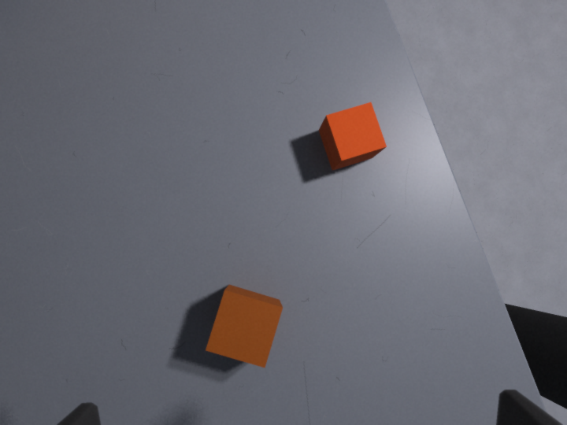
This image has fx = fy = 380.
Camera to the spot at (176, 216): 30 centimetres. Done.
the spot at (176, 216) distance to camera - 30 centimetres
